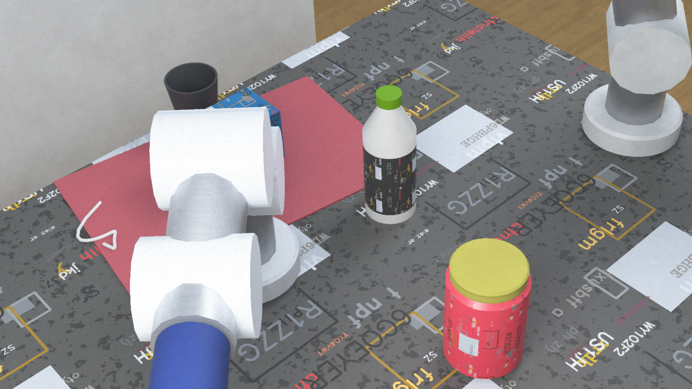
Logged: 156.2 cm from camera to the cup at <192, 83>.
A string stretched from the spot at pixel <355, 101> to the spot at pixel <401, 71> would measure 11.1 cm.
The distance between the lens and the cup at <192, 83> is 156.2 cm.
